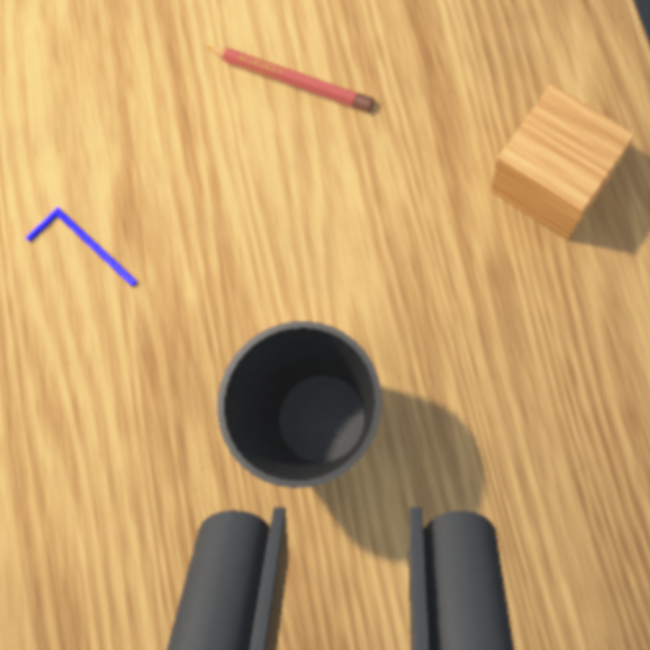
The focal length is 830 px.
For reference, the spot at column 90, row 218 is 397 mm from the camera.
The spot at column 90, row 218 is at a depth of 397 mm.
